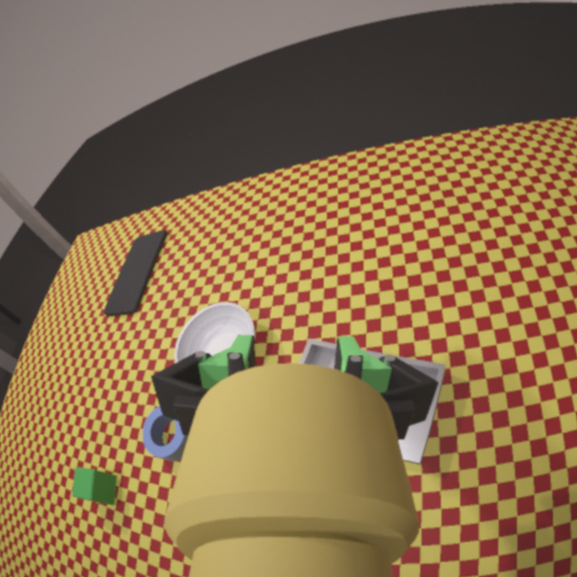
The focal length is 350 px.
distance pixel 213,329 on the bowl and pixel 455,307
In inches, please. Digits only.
9.4
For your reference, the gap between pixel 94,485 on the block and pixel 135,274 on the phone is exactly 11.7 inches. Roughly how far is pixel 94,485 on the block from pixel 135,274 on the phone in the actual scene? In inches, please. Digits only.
11.7
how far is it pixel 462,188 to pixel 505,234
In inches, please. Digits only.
3.2
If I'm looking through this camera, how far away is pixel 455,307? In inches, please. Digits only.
11
